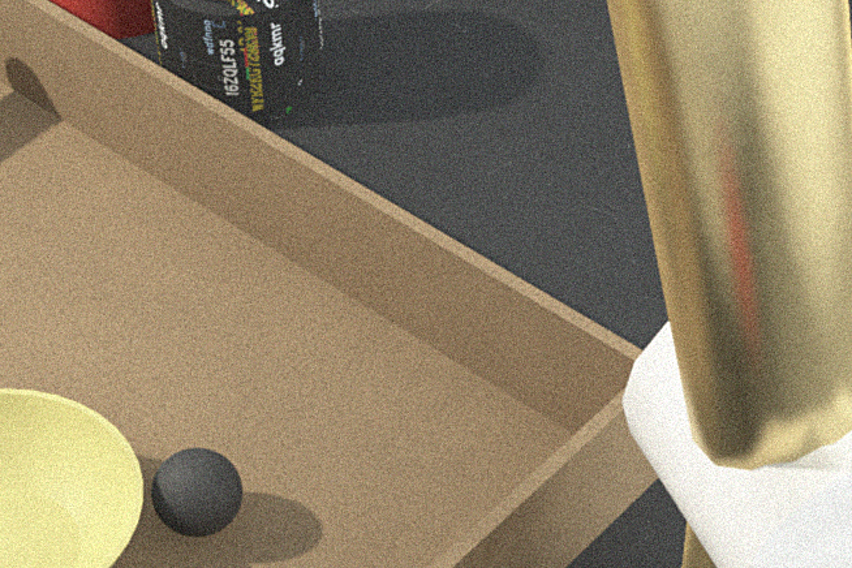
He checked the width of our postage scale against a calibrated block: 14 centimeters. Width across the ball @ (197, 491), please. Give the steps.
Distance from the camera ≈ 95.2 cm
Opposite edges: (151, 492), (241, 492)
Apparent size = 241 - 151 = 90 px
Focal length ≈ 2170 px
Physical size = distance from the camera * apparent size / focal length = 95.2 * 90 / 2170 = 3.9 cm
